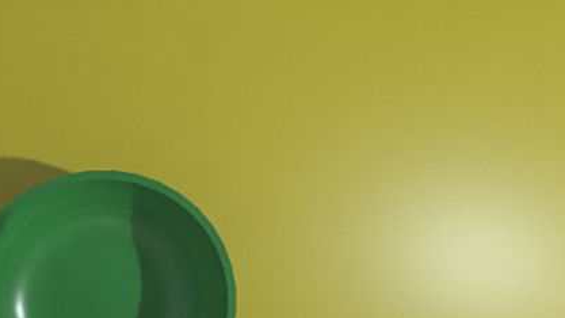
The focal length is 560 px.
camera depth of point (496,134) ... 275 mm
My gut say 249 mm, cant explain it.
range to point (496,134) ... 275 mm
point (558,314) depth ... 282 mm
